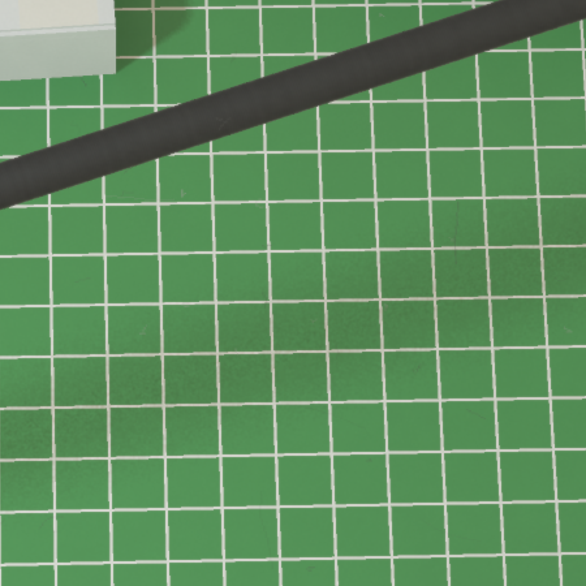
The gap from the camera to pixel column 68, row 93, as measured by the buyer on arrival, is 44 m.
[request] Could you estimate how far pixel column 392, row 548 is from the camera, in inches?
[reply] Roughly 42 in
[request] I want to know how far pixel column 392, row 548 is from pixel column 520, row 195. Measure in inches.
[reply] Roughly 3.5 in
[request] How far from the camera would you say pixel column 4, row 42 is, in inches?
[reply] Roughly 42.9 in
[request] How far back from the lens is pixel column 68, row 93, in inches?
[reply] About 43.6 in, going by the photo. Is 44 m a typo?
